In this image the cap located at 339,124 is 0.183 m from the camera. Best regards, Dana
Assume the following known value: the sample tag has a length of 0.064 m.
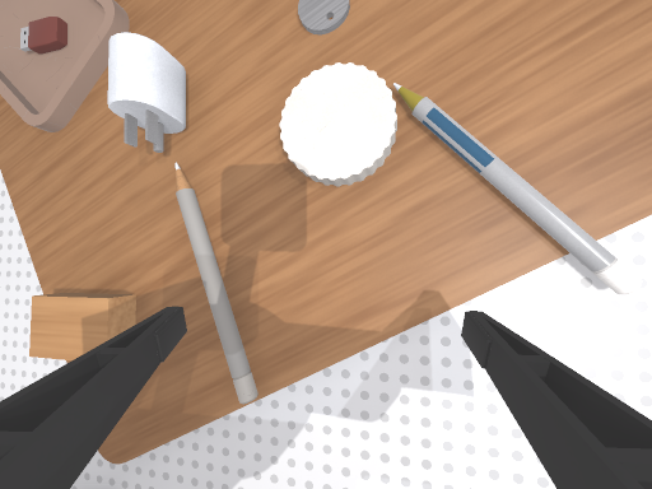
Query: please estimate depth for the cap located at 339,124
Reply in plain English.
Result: The depth is 0.183 m.
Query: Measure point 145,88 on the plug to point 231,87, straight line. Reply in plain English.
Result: Straight line: 0.058 m.
